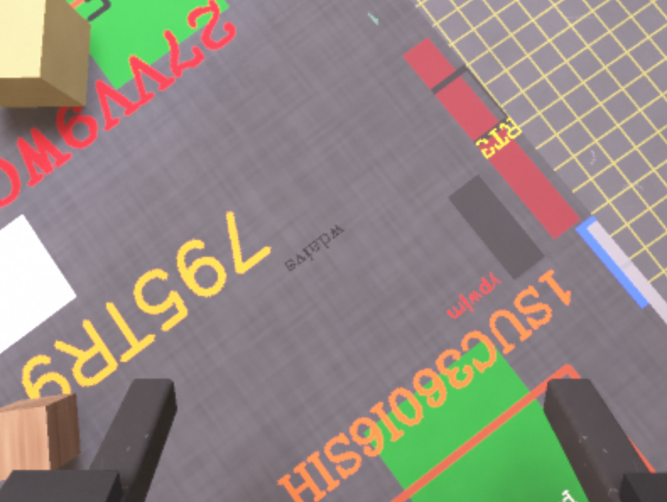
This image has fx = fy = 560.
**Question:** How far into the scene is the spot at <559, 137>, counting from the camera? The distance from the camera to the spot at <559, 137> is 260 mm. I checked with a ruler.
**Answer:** 260 mm from the camera.

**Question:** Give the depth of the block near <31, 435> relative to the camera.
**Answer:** Depth: 232 mm.

